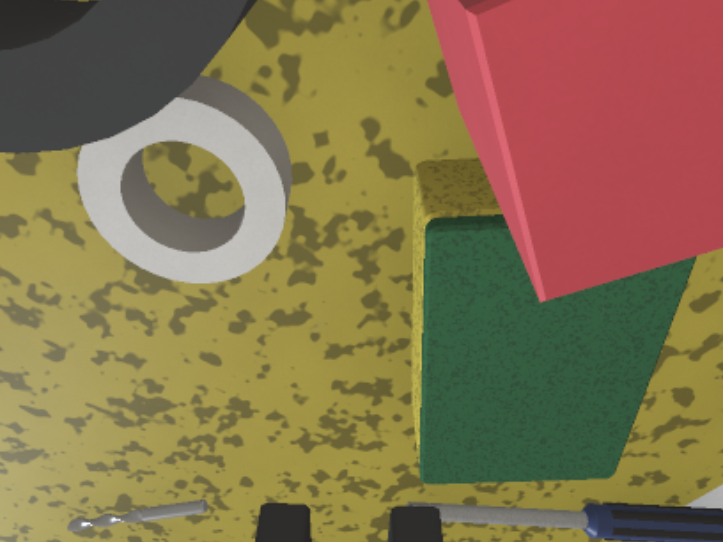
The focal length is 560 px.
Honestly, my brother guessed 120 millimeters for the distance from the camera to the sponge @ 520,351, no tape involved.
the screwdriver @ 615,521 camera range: 247 millimeters
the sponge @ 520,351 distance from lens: 152 millimeters
